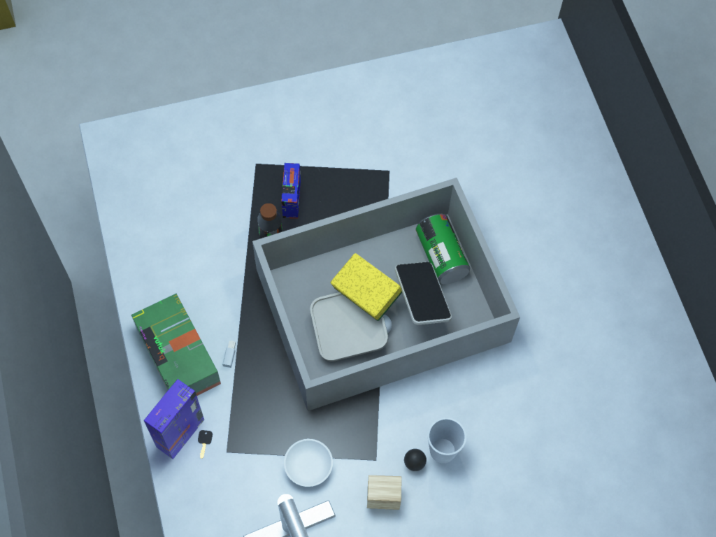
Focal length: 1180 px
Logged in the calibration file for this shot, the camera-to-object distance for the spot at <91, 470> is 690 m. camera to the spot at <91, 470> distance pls Roughly 2.53 m. The 690 m figure must have the wrong number or unit.
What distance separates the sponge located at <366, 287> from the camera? 2.14 m
